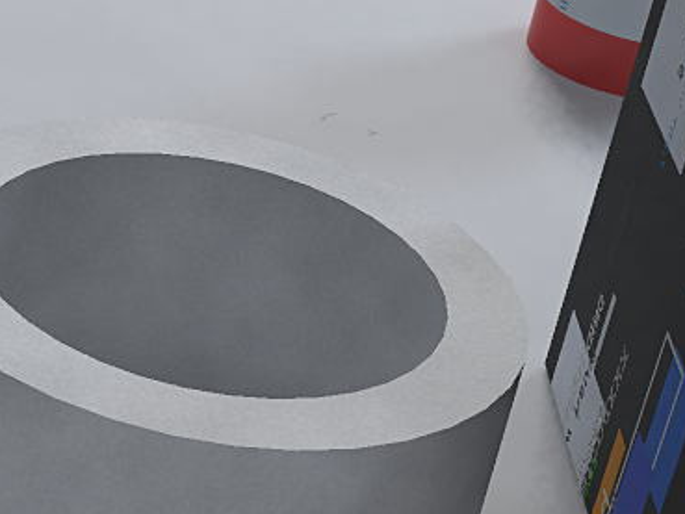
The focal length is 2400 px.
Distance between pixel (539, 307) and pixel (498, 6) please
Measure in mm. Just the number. 163
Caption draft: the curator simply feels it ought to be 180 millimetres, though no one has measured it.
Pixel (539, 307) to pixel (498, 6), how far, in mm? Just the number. 163
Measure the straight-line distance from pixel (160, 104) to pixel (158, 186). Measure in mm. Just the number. 131
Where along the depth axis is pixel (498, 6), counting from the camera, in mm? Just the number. 637
